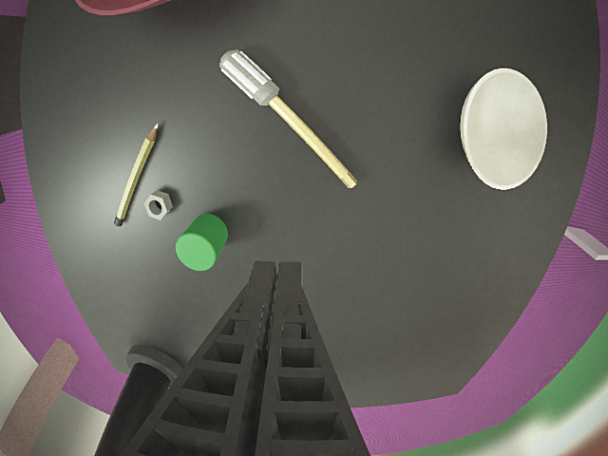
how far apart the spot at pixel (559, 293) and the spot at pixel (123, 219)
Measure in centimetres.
Roughly 257.3 centimeters in a straight line.

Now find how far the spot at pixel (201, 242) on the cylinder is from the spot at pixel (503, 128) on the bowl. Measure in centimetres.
Around 24.1 centimeters.

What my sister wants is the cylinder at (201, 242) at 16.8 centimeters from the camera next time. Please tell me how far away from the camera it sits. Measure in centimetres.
That's 16.3 centimeters.

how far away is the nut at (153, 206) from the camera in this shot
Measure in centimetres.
About 18.2 centimeters.

